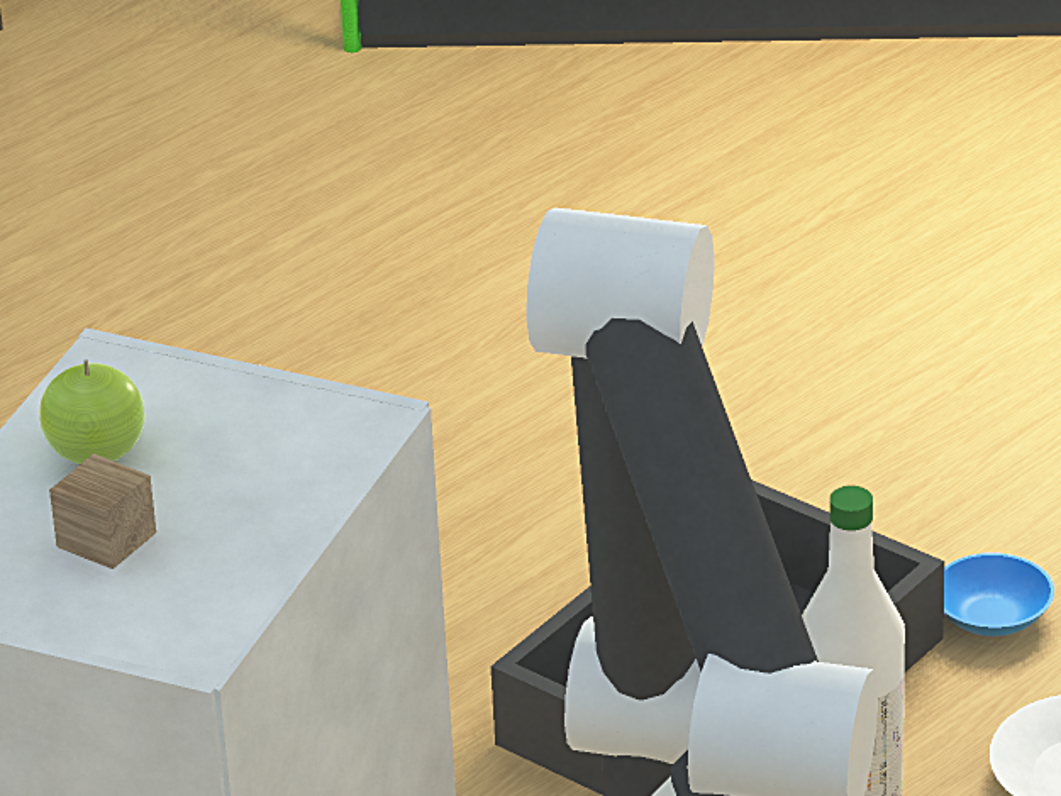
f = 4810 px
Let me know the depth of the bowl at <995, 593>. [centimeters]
around 372 cm
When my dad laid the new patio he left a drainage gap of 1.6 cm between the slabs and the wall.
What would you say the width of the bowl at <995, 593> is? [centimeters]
around 8 cm
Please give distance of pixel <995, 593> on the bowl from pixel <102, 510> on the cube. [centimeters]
around 110 cm
